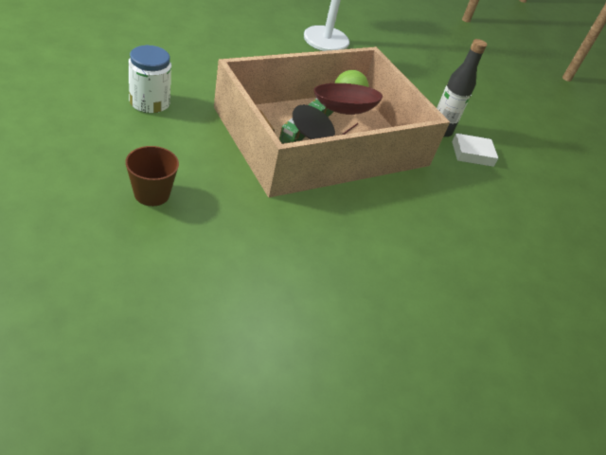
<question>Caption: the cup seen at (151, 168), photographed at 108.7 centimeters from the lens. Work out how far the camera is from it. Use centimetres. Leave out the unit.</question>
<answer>108.7</answer>
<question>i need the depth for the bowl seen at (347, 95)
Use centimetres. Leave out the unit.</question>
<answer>129.5</answer>
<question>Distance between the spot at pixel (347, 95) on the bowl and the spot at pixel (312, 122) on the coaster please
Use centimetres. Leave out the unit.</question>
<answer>11.1</answer>
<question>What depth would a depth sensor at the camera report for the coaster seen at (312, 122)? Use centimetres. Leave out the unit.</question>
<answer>126.1</answer>
